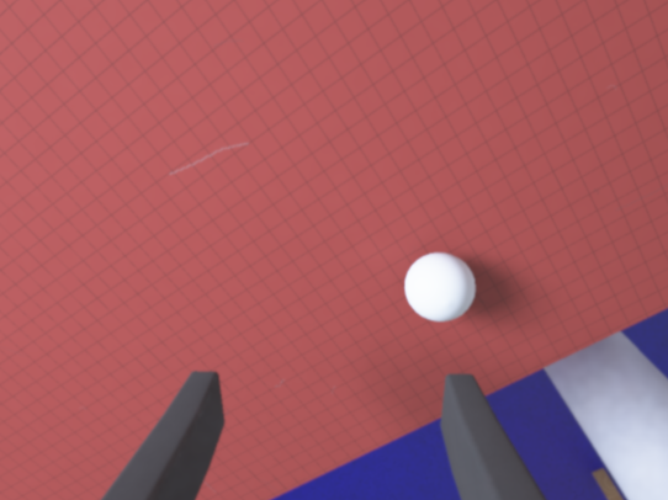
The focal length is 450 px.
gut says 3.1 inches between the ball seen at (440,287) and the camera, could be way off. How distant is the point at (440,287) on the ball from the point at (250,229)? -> 3 inches.
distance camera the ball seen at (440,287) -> 6.4 inches.
